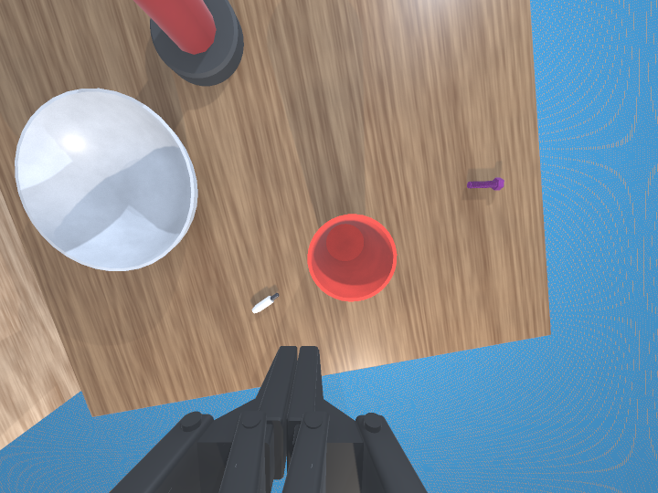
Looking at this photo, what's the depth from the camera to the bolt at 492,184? 27.9 cm
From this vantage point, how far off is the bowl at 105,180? 28.3 cm
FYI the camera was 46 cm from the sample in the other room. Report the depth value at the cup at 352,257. 29.9 cm
